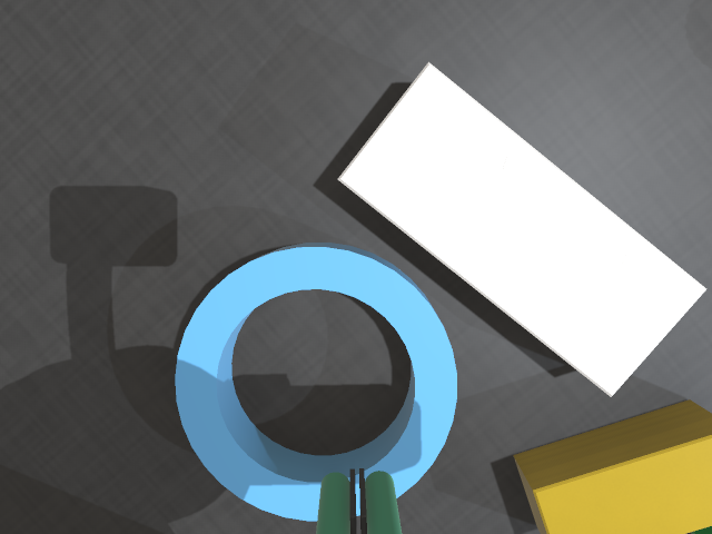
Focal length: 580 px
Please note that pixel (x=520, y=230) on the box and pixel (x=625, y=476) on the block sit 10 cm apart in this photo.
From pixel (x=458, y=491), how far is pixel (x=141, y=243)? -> Approximately 17.1 cm.
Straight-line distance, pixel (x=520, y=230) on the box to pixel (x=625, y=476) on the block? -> 10 cm.
